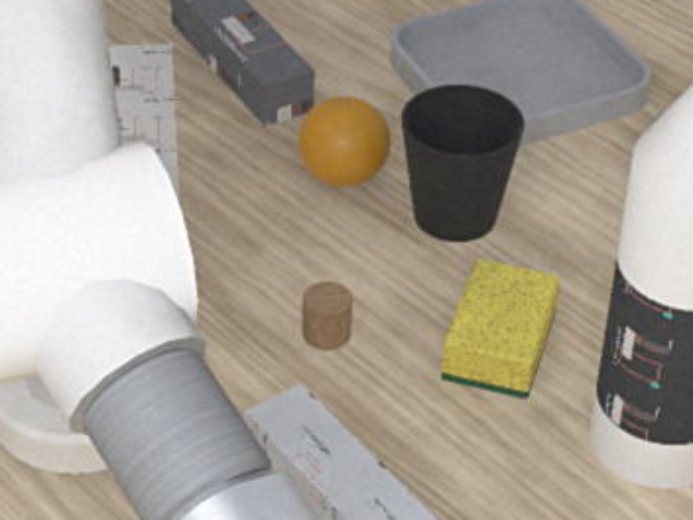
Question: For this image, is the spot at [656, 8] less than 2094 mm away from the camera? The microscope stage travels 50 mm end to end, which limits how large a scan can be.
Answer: yep

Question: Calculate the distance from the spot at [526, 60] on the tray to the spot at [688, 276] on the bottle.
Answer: 515 mm

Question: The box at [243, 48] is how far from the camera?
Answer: 1459 mm

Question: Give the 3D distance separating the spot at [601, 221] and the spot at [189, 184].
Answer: 319 mm

